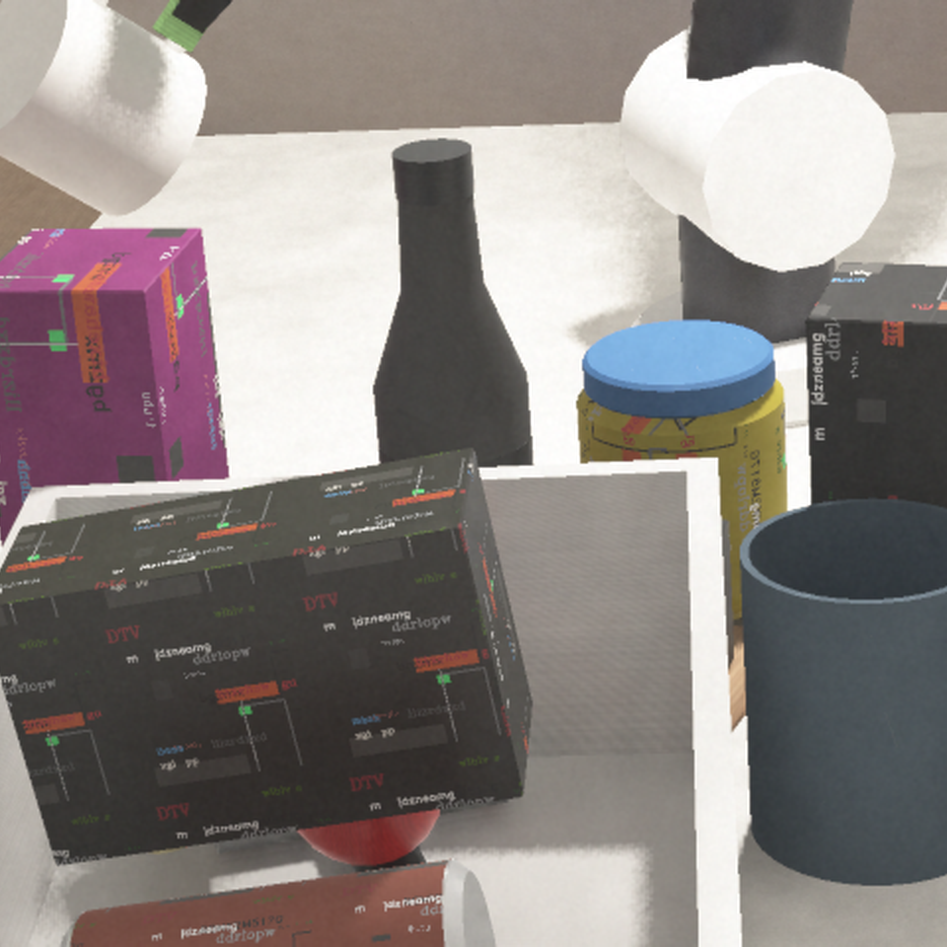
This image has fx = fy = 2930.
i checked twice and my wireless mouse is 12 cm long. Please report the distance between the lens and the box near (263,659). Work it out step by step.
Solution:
True size: about 16.3 cm
Opposite edges: (9, 707), (512, 619)
Apparent size = sqrt((512 - 9)^2 + (707 - 619)^2) = 511 px
Depth = focal length * true size / apparent size = 2930 * 16.3 / 511 = 93.5 cm
